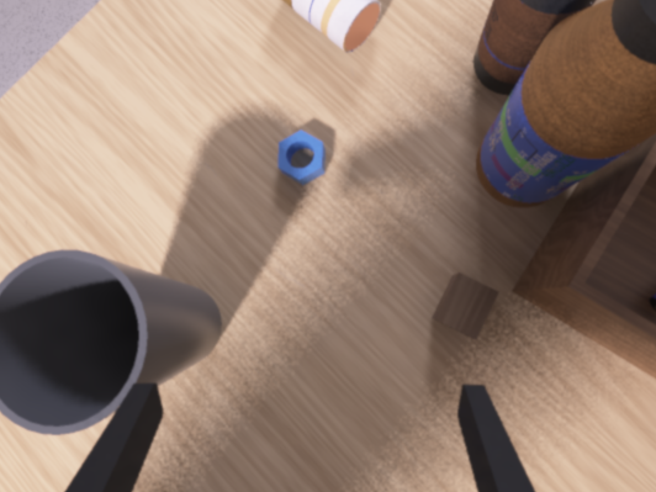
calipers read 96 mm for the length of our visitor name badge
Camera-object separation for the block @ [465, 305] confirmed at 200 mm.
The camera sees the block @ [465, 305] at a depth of 200 mm.
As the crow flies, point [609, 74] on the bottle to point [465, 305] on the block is 110 mm.
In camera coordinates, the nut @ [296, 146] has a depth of 234 mm.
